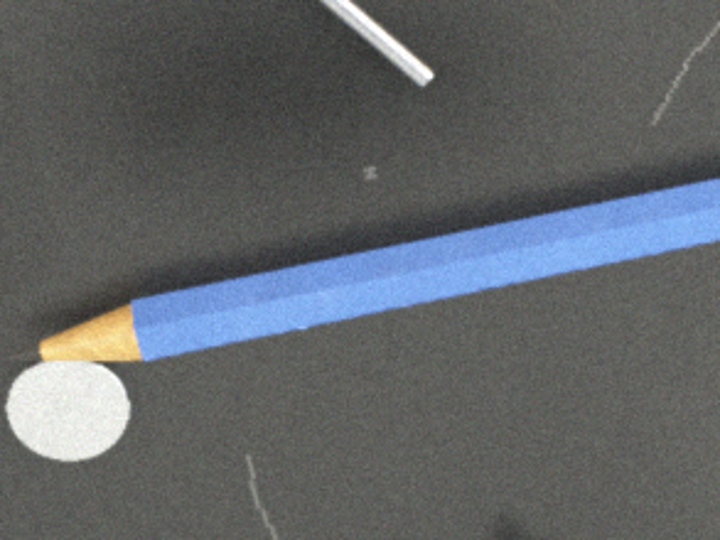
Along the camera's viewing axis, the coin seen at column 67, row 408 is 197 mm out.
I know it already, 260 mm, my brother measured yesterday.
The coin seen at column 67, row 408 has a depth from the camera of 260 mm.
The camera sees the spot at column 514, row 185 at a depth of 253 mm.
